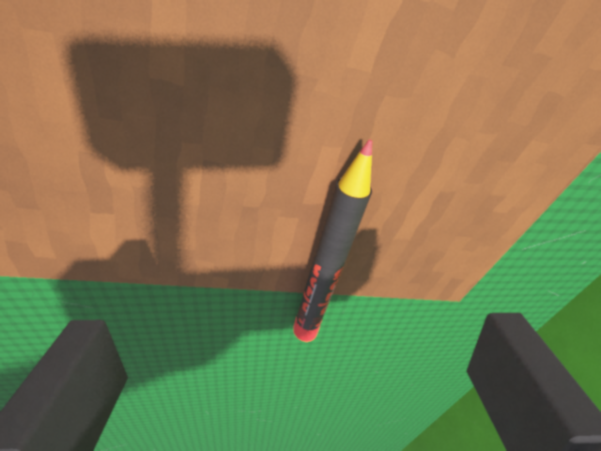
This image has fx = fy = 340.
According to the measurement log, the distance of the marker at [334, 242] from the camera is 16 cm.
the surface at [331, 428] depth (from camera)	41 cm
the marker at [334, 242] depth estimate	16 cm
